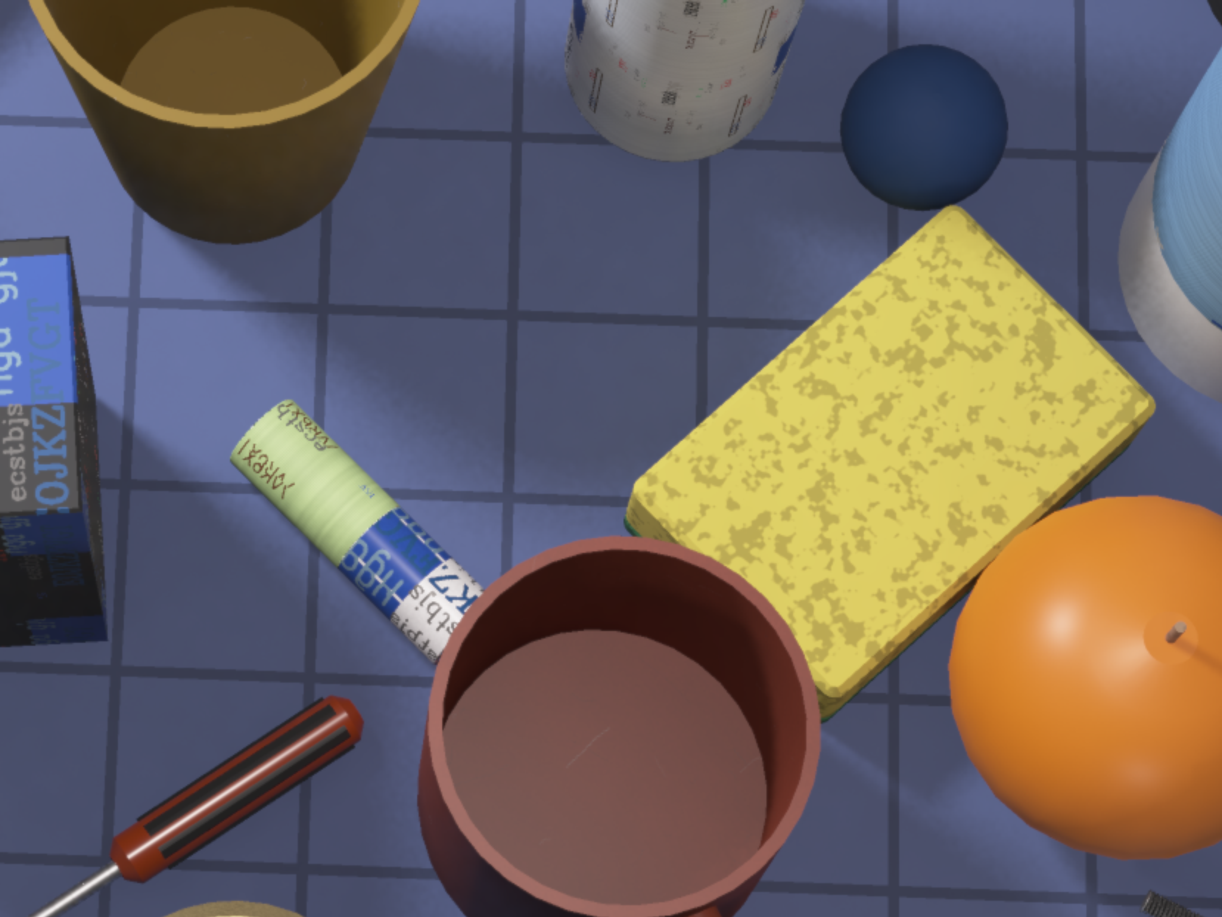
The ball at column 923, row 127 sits 926mm from the camera.
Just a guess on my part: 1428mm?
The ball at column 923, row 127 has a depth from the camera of 926mm.
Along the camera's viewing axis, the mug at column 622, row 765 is 925mm out.
